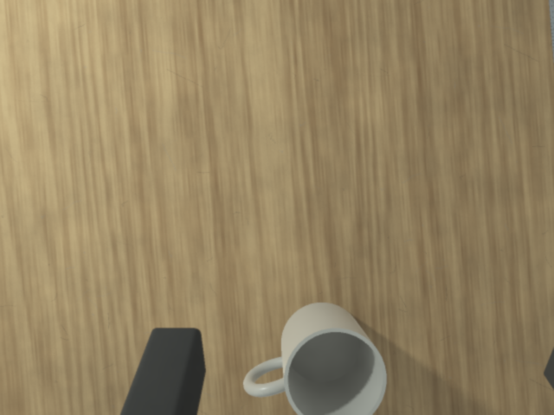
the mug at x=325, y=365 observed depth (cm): 42
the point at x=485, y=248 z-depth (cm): 43
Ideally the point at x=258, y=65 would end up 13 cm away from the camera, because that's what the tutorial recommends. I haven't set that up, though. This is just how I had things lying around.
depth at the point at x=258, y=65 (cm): 42
